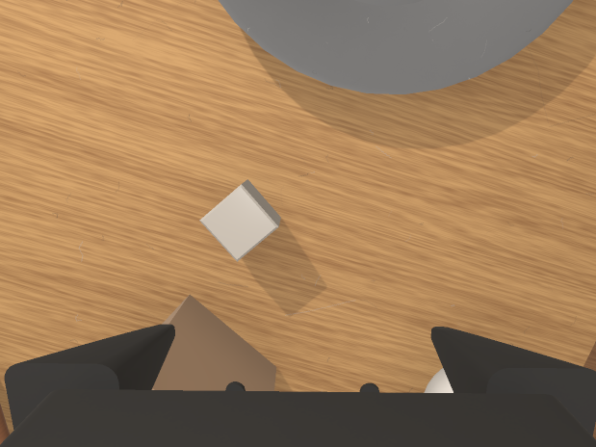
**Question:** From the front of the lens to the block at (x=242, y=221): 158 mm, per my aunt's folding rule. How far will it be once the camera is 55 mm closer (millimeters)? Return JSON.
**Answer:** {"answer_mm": 103}

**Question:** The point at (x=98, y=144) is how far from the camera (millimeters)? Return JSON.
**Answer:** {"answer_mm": 174}

